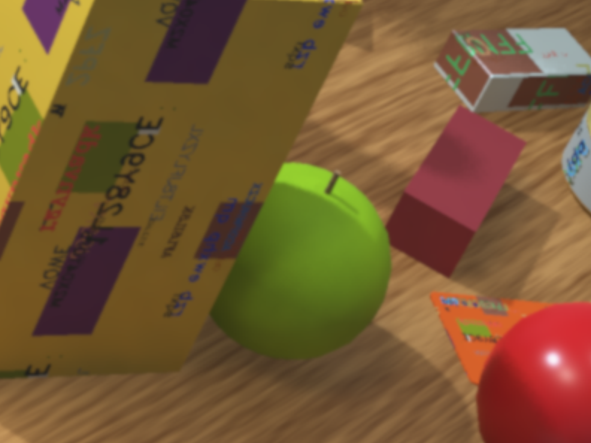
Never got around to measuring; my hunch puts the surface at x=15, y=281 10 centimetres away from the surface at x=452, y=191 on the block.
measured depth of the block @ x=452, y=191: 101.7 centimetres
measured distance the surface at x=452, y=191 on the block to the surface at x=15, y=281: 25.5 centimetres
